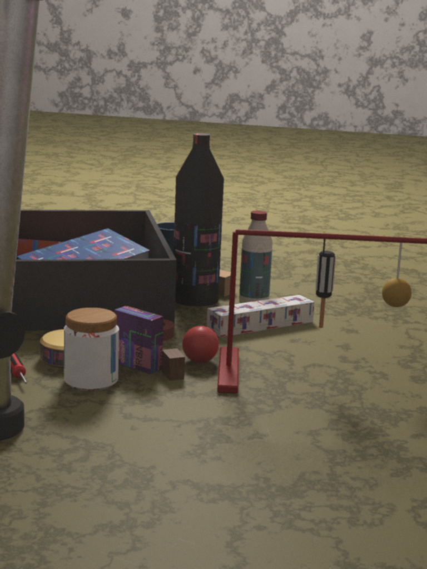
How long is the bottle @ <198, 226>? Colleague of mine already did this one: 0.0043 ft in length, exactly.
I think there's been a mix-up: it looks like 1 ft, not 0.0043 ft.

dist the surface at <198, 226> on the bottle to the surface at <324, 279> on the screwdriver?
Roughly 1.2 ft

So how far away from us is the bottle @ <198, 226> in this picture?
Roughly 5.4 ft

